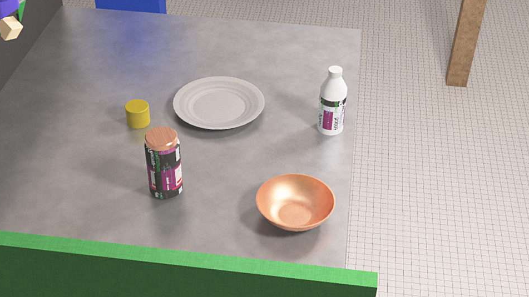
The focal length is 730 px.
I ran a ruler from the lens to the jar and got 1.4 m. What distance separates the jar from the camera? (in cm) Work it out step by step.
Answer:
Distance from the camera ≈ 140.0 cm (from the question)
Answer: 140.0 cm
